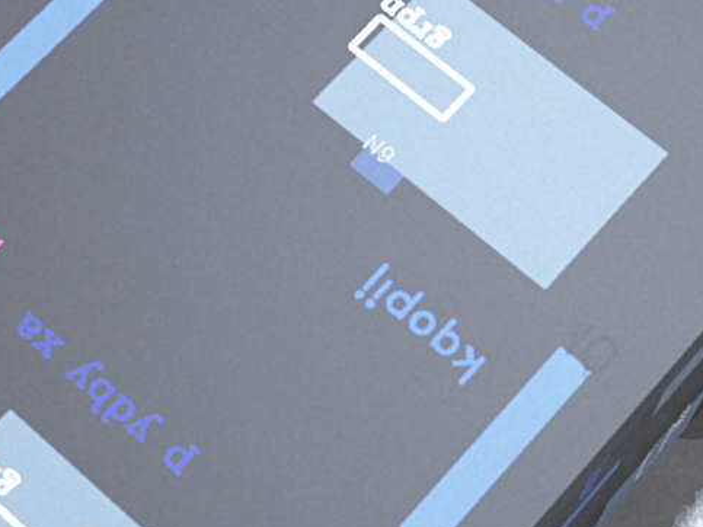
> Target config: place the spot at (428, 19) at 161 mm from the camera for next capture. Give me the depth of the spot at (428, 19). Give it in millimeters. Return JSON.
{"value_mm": 199}
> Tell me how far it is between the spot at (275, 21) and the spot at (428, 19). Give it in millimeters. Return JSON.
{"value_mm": 14}
